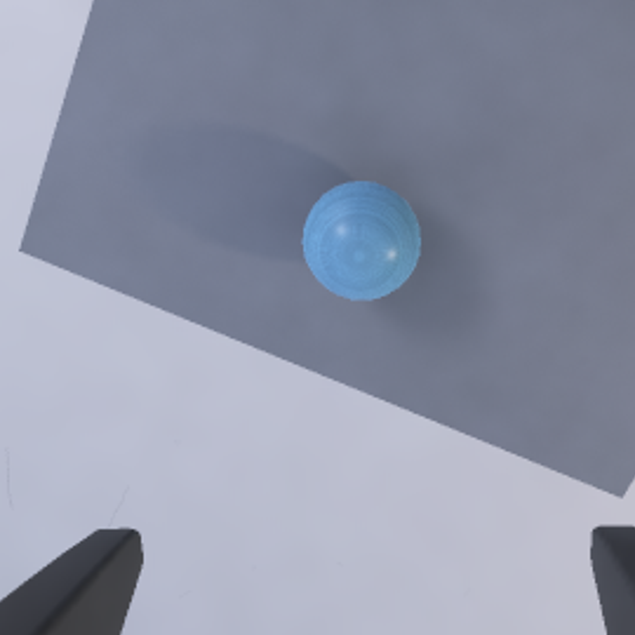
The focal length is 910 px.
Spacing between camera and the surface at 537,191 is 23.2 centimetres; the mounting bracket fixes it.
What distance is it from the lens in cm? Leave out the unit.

23.2

